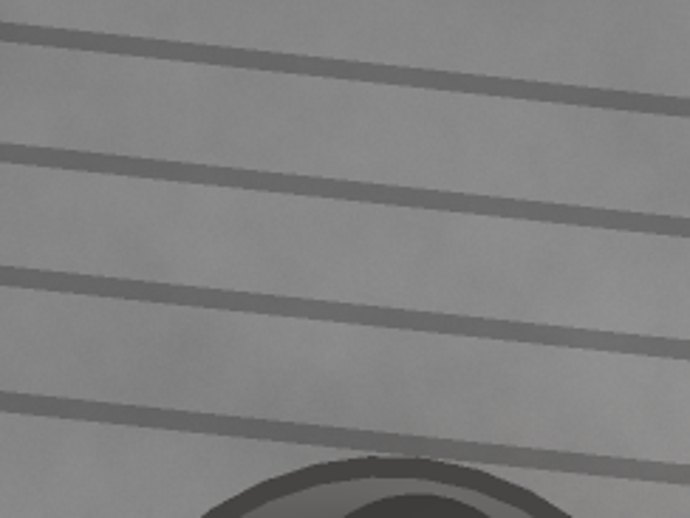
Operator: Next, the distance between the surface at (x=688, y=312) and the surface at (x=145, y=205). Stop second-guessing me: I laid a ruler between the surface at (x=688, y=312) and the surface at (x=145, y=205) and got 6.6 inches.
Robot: 6.6 inches
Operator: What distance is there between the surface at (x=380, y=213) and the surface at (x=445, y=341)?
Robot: 1.7 inches
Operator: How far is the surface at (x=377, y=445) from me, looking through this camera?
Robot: 11.1 inches
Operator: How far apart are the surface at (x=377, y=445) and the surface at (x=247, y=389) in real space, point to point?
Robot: 1.7 inches
